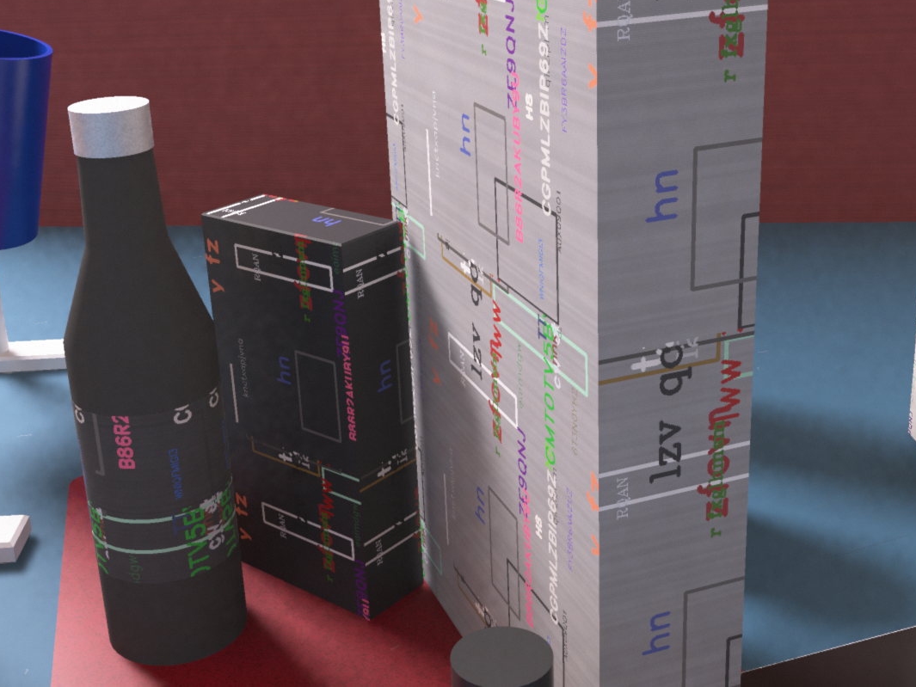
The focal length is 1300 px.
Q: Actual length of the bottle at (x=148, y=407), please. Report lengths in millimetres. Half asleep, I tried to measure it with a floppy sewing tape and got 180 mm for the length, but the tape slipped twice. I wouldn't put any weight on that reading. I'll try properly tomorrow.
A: ~235 mm.
